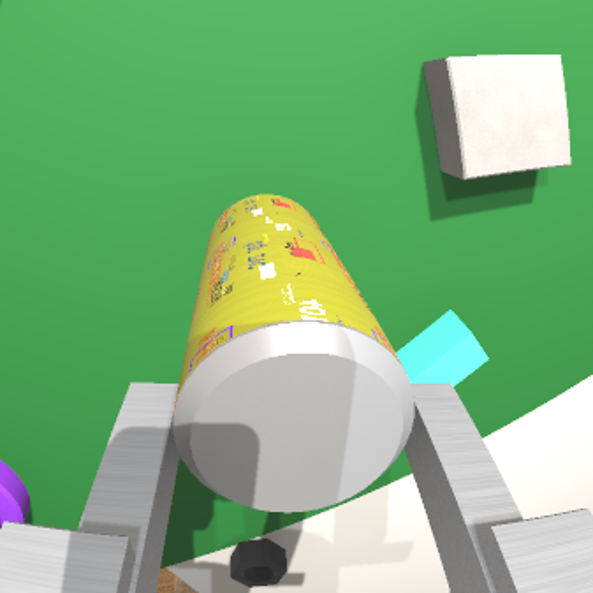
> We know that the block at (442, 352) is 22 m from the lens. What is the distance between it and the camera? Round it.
About 22 cm, going by the photo. Is 22 m a typo?
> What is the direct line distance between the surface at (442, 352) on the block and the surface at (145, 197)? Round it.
Roughly 16 cm.
